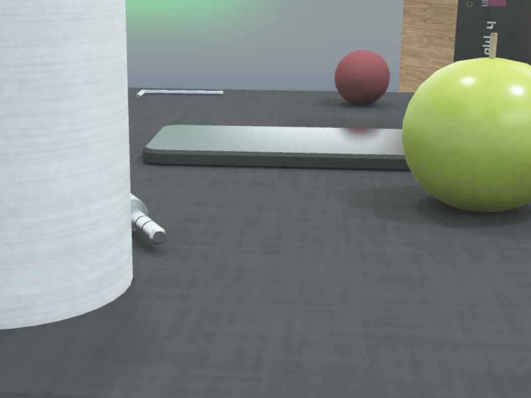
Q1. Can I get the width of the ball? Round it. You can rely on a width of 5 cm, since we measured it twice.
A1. 5 cm.

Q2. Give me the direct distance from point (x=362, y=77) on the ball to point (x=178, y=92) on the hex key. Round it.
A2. 19 cm.

